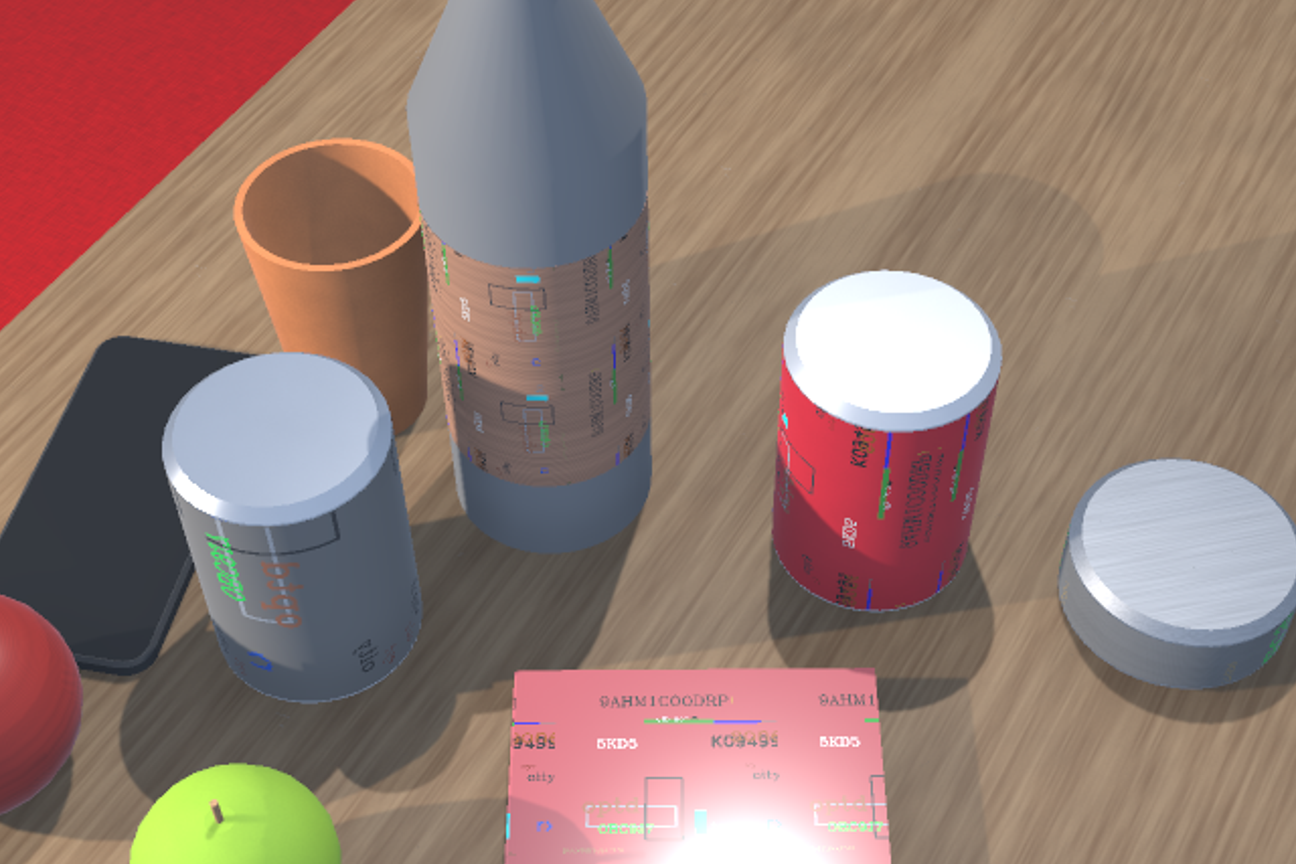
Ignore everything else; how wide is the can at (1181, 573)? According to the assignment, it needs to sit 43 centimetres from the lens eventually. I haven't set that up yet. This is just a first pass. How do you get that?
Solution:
Depth ≈ 71.0 cm
Edge pixels: (1068, 535), (1294, 611)
Size in pixels = sqrt((1294 - 1068)^2 + (611 - 535)^2) = 238 px
Focal length ≈ 2000 px
Physical size = depth * size in pixels / focal length = 71.0 * 238 / 2000 = 8.4 cm
